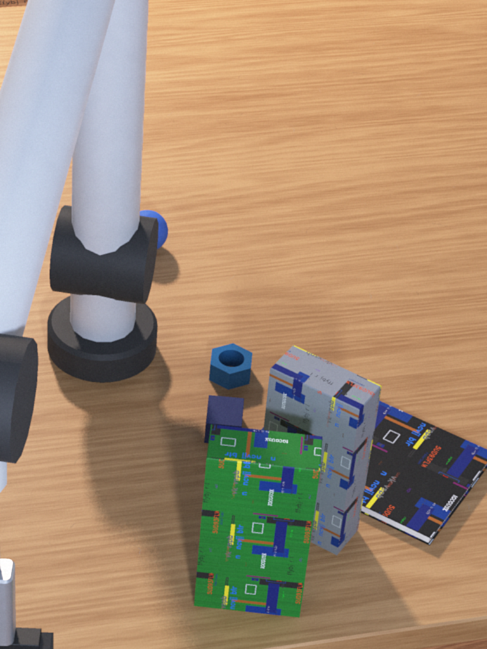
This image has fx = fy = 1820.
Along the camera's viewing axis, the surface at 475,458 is 1.65 metres out.
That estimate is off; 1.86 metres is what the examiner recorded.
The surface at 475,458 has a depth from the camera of 1.86 metres.
